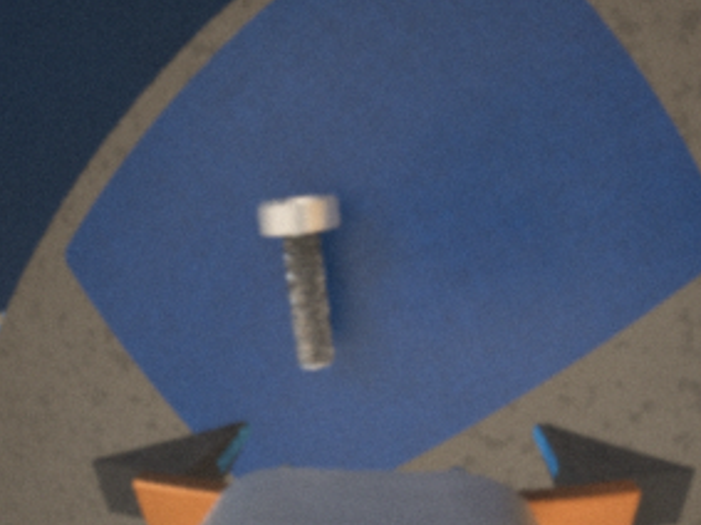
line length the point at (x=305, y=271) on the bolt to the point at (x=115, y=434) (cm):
23.3
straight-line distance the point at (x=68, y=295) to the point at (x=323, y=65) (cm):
23.9
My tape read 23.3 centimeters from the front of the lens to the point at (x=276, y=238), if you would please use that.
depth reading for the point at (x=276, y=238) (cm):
23.3
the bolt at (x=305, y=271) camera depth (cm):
20.5
